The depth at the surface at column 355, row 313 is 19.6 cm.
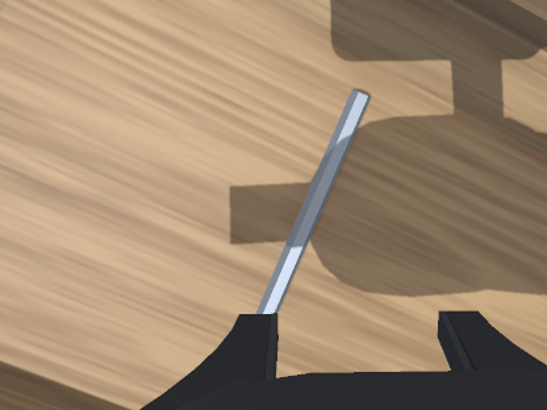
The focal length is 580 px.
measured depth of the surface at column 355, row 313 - 19.6 cm
